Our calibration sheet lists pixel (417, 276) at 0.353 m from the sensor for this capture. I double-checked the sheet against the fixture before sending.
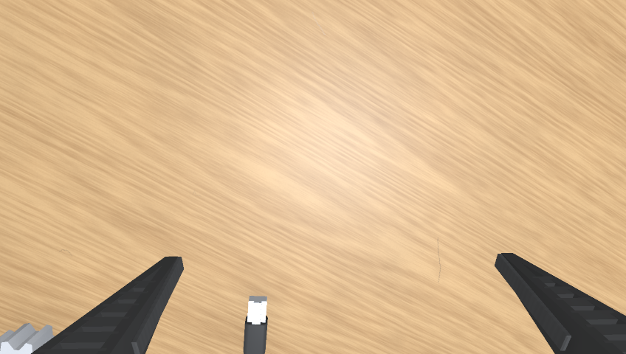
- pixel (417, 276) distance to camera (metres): 0.353
